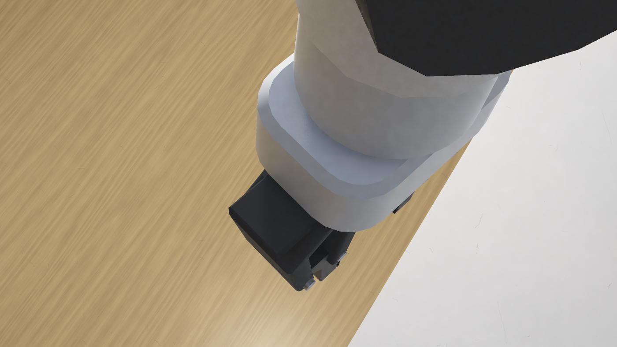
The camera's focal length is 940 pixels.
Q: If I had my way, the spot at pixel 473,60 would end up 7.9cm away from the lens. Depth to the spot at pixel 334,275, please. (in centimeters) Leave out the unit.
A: 129.1
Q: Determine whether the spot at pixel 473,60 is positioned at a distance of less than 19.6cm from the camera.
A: Yes
